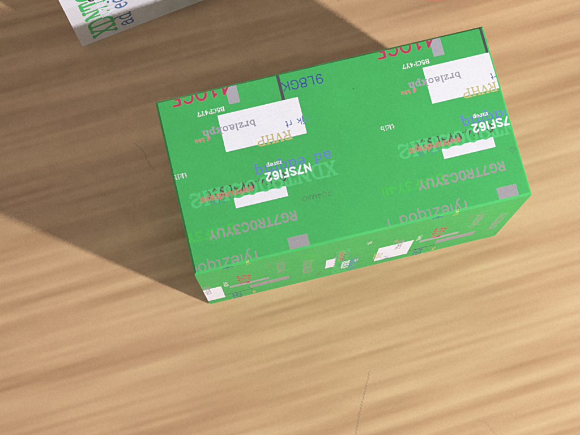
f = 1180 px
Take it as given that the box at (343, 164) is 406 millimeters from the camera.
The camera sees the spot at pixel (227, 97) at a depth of 411 millimeters.
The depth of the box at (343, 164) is 406 millimeters.
